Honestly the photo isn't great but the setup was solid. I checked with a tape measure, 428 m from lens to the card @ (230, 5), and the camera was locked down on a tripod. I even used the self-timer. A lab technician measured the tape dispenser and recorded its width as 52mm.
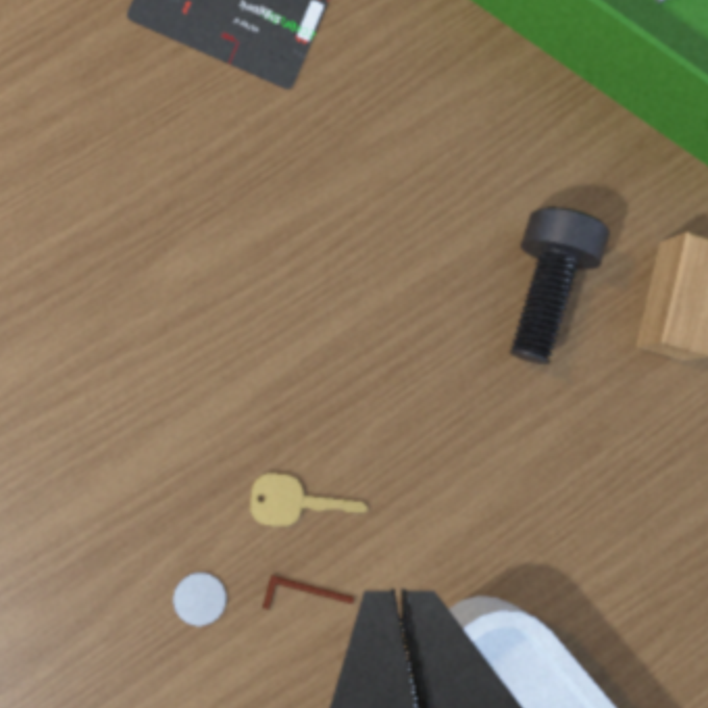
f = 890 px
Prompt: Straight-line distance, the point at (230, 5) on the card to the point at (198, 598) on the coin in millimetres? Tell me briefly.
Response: Close to 282mm.

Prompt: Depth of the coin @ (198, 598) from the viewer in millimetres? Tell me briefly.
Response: About 404mm from the camera.

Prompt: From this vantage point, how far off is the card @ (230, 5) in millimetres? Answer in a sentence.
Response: I think there's been a mix-up: it looks like 428mm, not 428 m.

